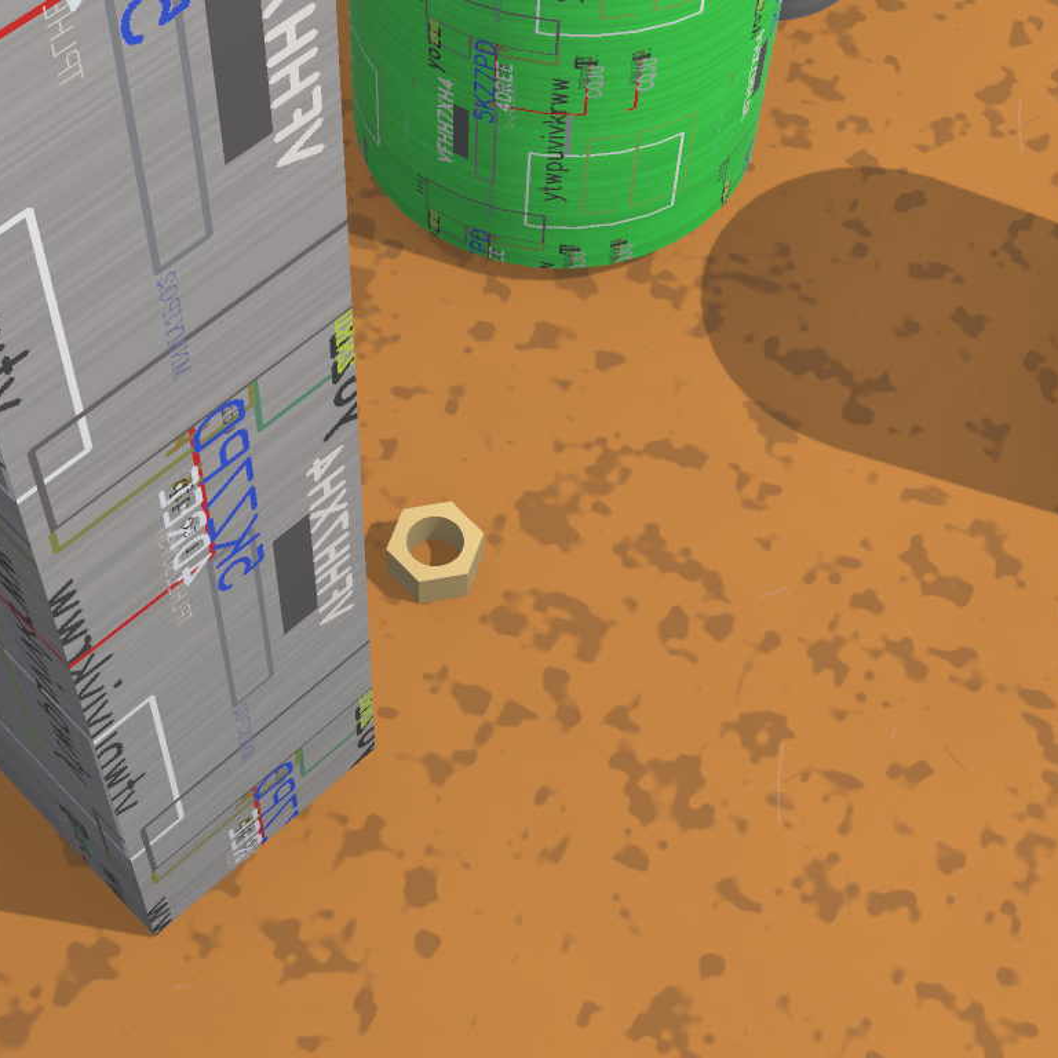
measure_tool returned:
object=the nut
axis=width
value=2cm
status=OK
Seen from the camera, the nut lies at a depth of 45cm.
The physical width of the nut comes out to 2cm.
